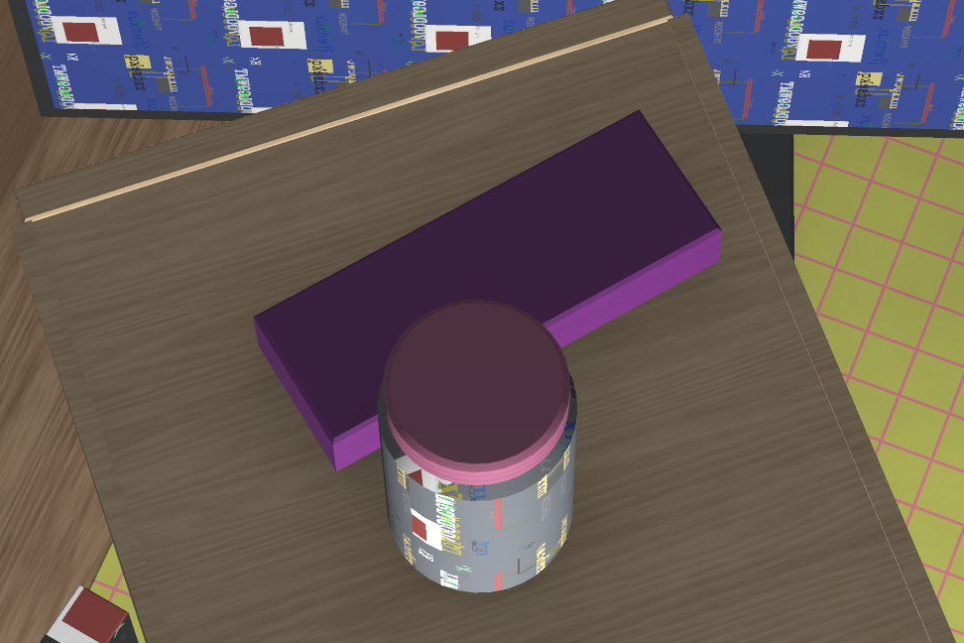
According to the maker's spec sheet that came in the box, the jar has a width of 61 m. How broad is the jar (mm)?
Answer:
It looks closer to 61 millimeters, so I'd double-check that 61 m.
